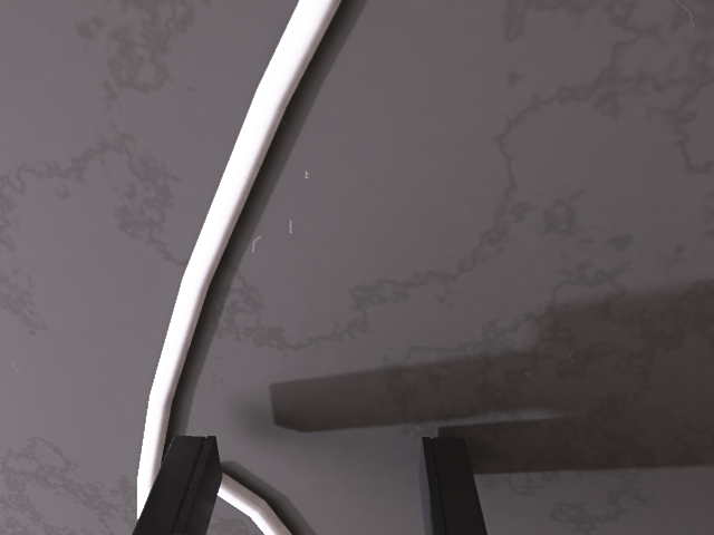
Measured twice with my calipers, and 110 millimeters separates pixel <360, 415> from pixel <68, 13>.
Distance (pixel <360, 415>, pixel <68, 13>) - 110 millimeters
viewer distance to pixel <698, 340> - 107 millimeters
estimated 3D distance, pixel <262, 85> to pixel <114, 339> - 85 millimeters
